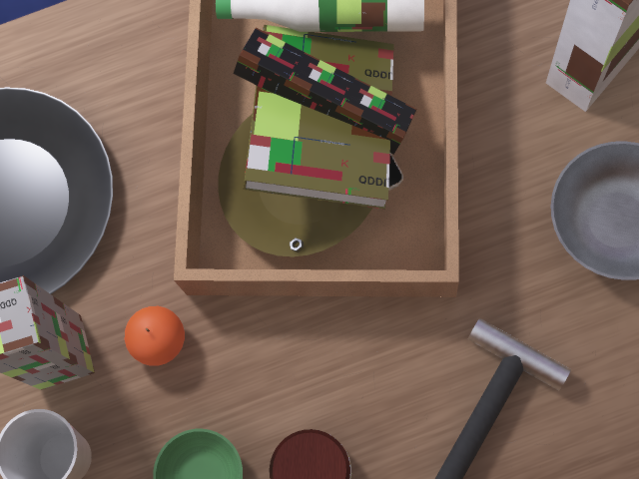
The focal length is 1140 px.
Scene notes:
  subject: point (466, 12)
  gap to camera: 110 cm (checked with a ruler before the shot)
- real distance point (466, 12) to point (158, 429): 49 cm
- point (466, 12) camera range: 110 cm
